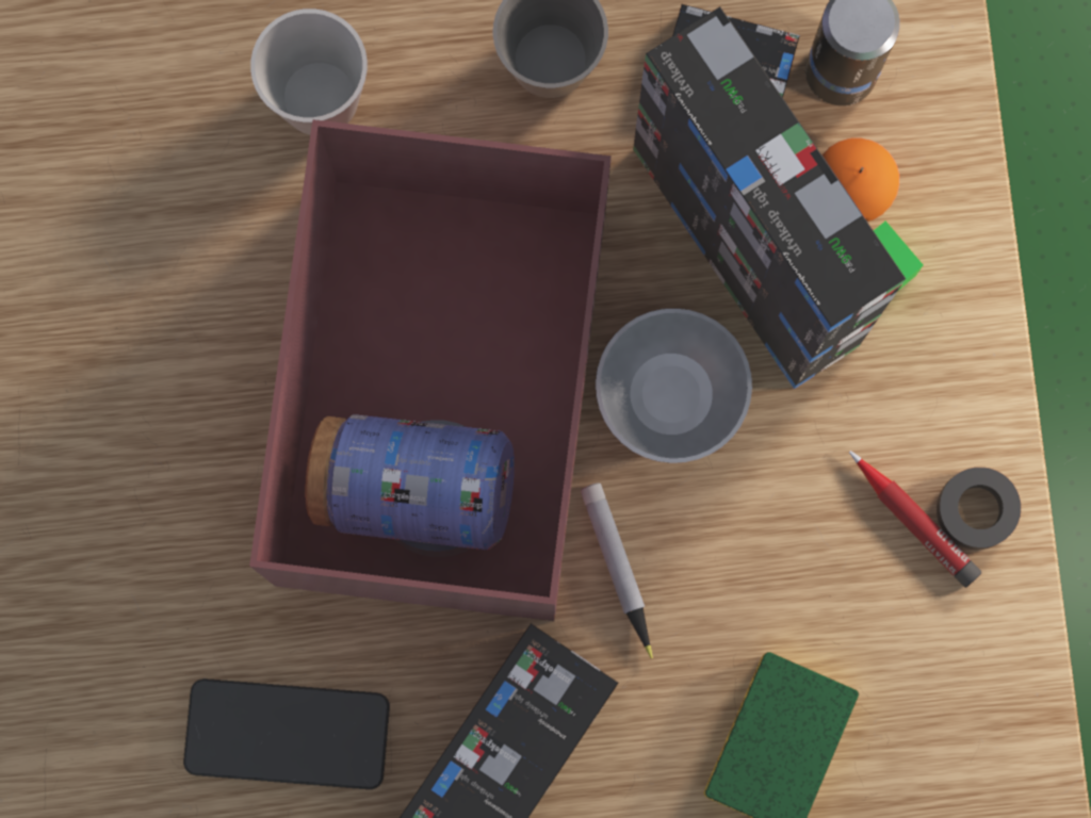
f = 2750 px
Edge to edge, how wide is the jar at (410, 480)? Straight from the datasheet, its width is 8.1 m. It looks closer to 0.08 m, so I'd double-check that 8.1 m.
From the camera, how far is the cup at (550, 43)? Roughly 2 m from the viewpoint.
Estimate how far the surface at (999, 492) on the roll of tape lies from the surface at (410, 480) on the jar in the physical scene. I'd say 0.43 m.
